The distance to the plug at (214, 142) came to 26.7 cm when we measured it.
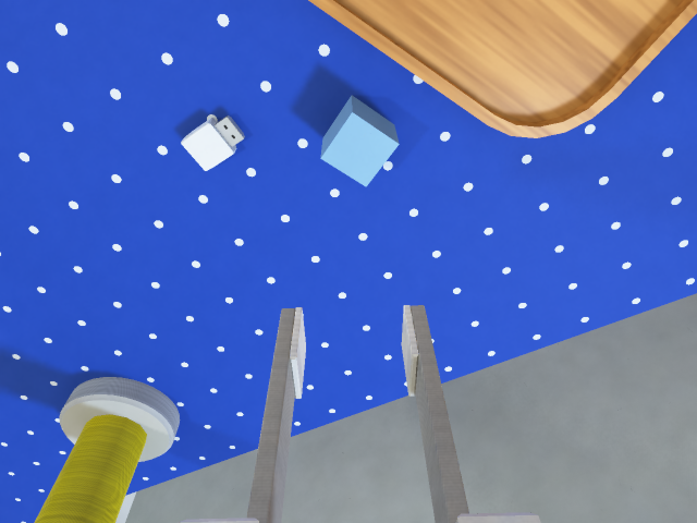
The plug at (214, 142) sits 26.7 cm from the camera.
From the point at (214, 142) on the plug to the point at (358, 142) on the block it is 8.5 cm.
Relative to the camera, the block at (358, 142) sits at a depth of 24.6 cm.
